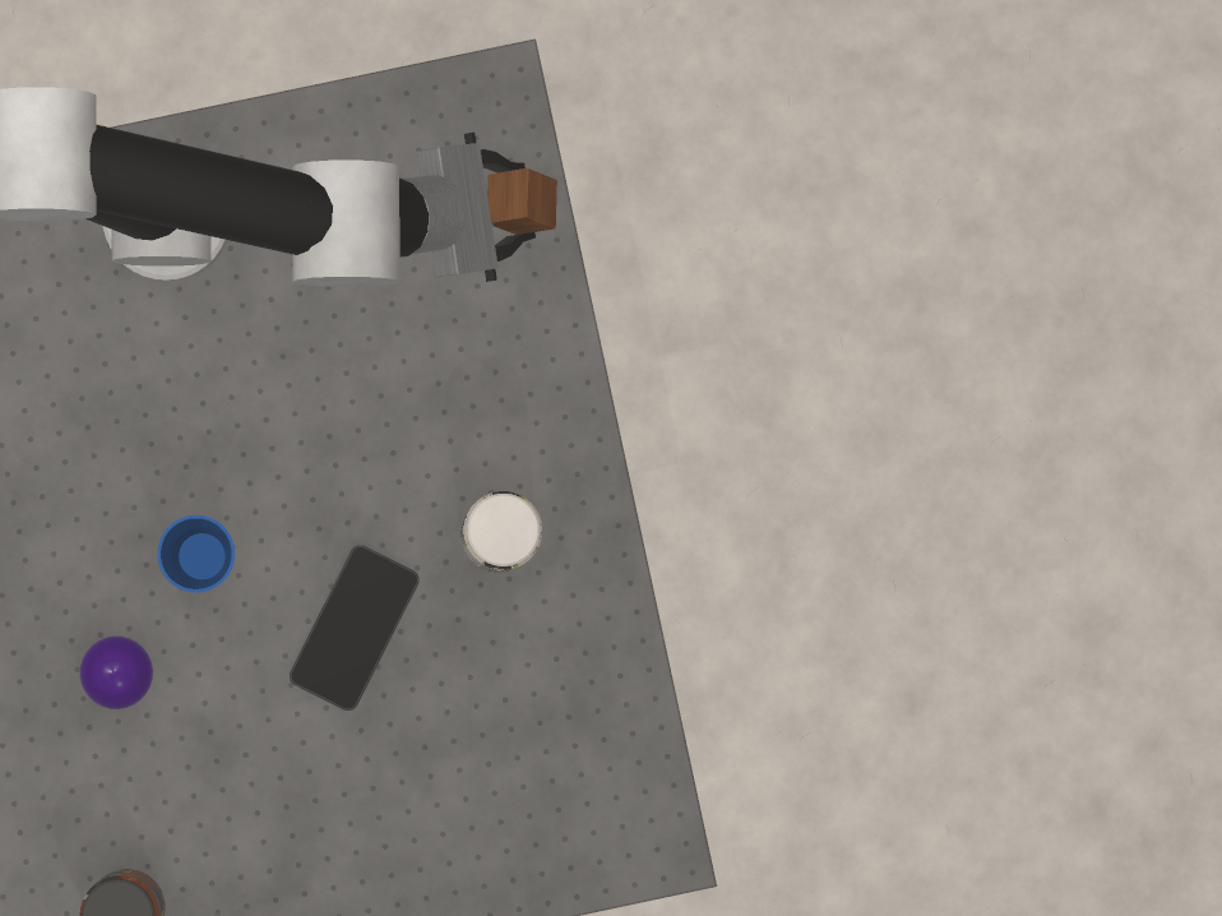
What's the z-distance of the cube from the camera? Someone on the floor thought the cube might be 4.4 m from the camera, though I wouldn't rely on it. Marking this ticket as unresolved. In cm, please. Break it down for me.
Physical span: about 5.9 cm
Opposite edges: (489, 201), (555, 201)
Span in pixels = 555 - 489 = 66 px
Focal length: about 3720 px
Depth = focal length * physical span / span in pixels = 3720 * 5.9 / 66 = 332.5 cm
